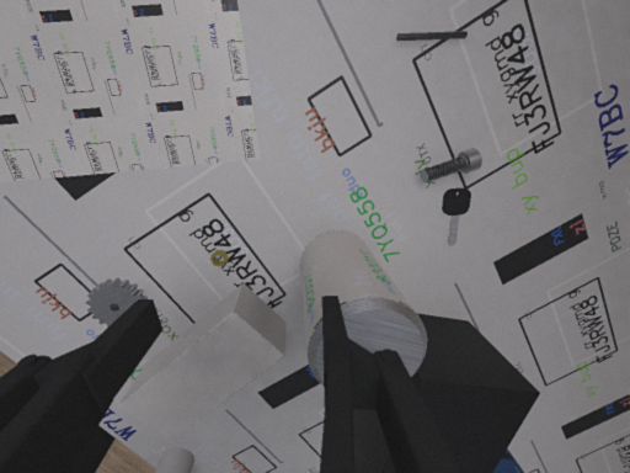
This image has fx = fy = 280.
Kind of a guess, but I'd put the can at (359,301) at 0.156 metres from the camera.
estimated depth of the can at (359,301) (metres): 0.139
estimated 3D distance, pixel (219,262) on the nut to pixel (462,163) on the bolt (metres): 0.223
